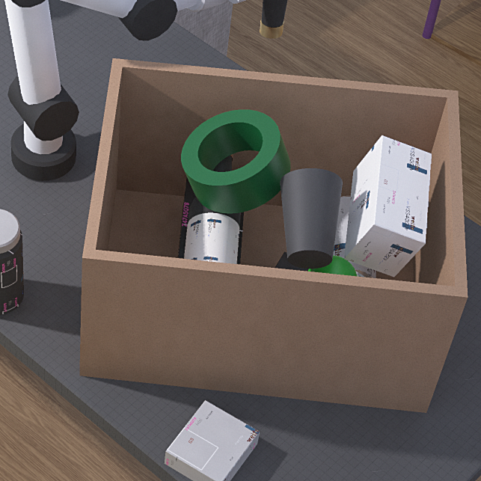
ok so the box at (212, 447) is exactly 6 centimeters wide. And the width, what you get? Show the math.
True size ~ 6.0 cm (from the question)
Answer: 6.0 cm
